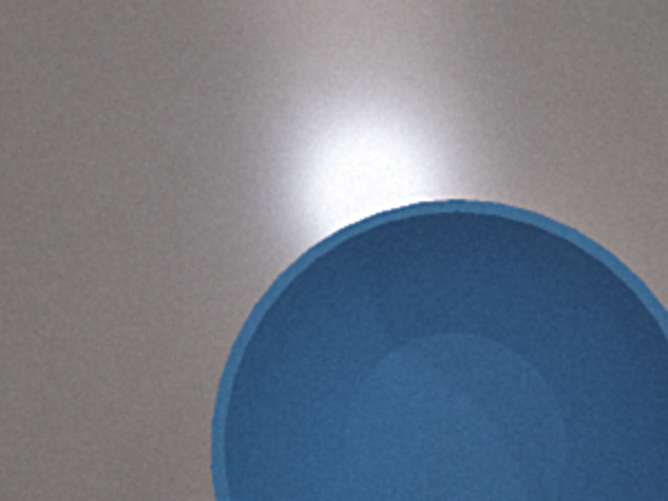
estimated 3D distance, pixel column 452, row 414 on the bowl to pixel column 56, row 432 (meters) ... 0.101
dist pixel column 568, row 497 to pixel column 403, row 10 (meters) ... 0.14
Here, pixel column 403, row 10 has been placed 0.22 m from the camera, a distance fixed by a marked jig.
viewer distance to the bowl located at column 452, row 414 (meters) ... 0.18
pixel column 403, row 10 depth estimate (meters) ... 0.22
